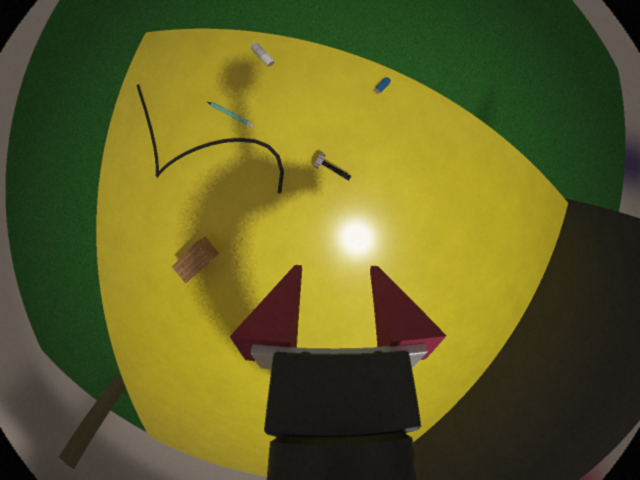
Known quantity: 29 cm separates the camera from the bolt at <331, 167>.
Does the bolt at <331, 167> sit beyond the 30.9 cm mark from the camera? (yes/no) no
